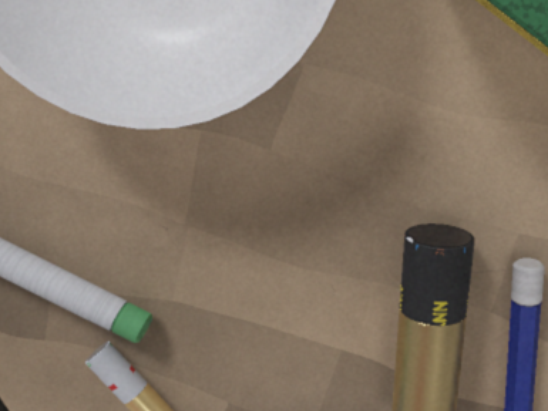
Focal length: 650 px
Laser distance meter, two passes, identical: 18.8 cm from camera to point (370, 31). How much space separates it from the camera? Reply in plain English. Depth: 18.8 cm.
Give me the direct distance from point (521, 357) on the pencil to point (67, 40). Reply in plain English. Straight line: 16.9 cm.
